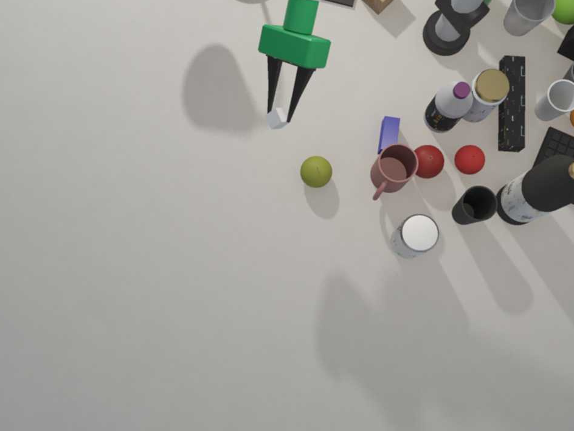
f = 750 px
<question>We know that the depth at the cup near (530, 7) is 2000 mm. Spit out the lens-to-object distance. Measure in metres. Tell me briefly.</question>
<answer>The answer is 2 meters.</answer>
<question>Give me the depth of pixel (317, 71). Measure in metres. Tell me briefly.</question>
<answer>It's 1.99 meters away.</answer>
